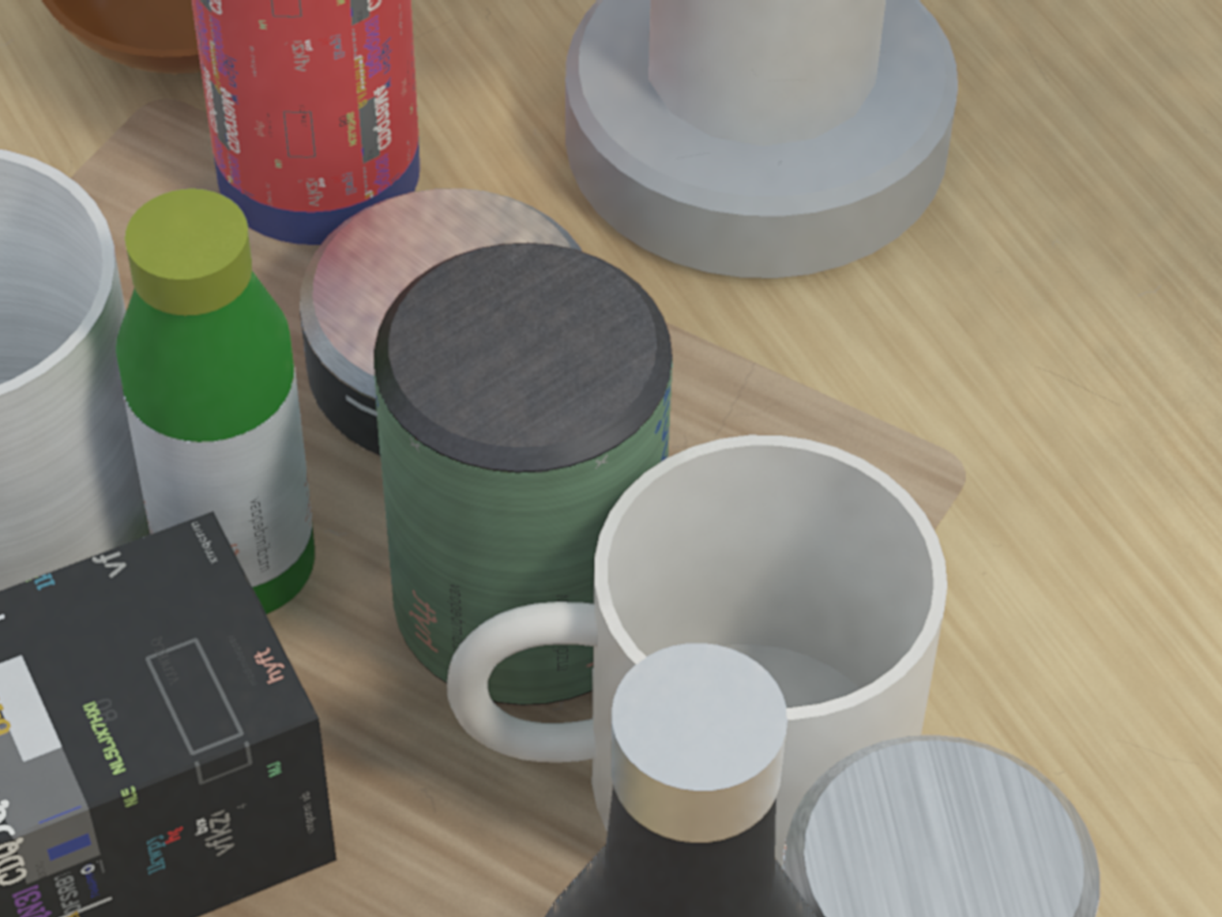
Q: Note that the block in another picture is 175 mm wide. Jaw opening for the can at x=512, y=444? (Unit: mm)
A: 72 mm
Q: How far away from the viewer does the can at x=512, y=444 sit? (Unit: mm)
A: 677 mm
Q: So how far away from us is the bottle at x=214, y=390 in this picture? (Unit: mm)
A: 707 mm
